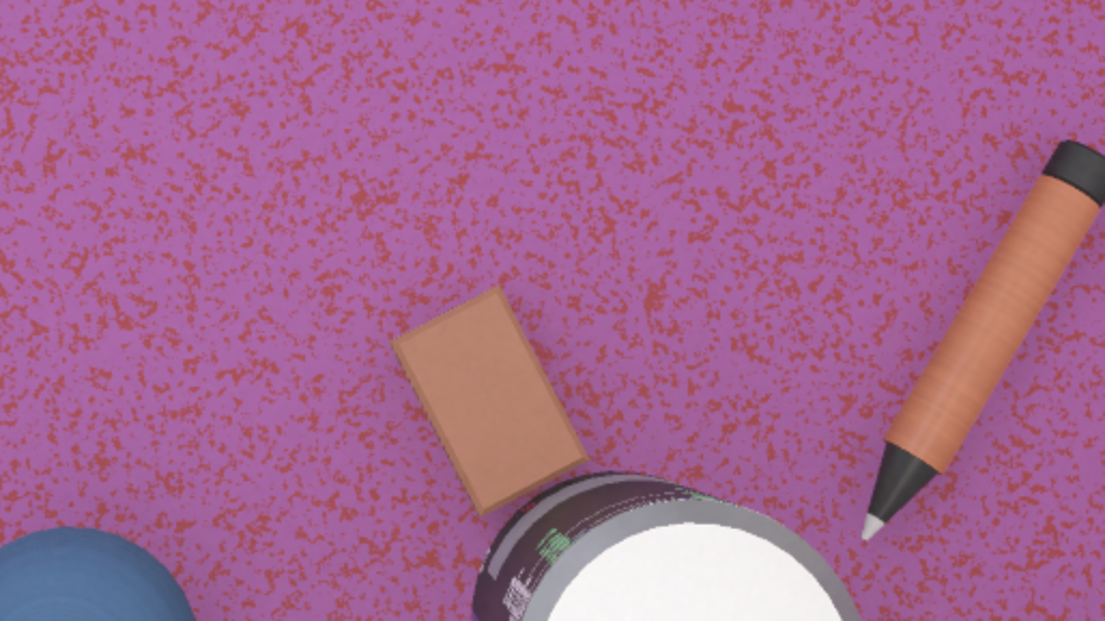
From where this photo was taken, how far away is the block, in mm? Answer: I'd estimate 557 millimetres.
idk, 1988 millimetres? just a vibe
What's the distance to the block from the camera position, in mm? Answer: Depth: 557 millimetres.
